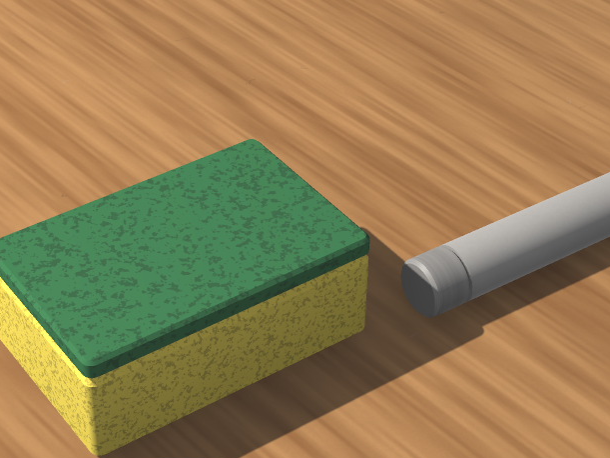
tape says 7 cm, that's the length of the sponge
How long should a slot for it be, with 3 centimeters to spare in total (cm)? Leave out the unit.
10

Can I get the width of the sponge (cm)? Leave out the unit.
4.7

